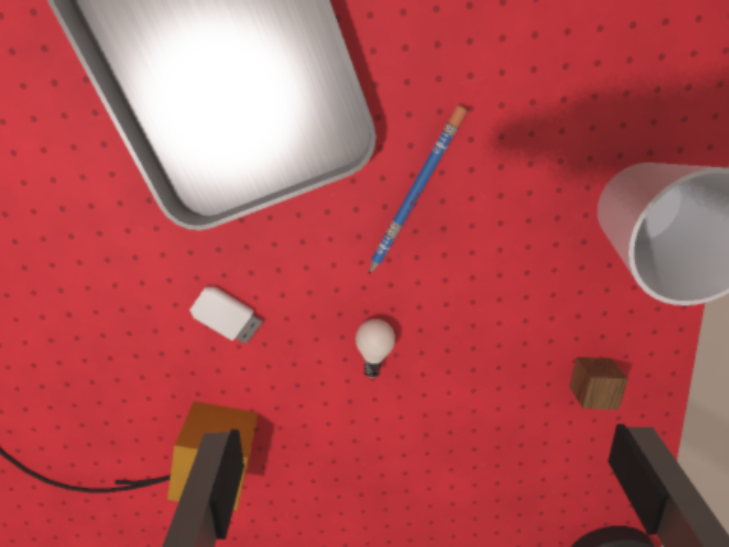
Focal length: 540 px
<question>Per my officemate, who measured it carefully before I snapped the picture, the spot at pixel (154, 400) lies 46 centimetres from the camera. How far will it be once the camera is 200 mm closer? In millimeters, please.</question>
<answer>Going by the figure you gave, it's 260 mm.</answer>
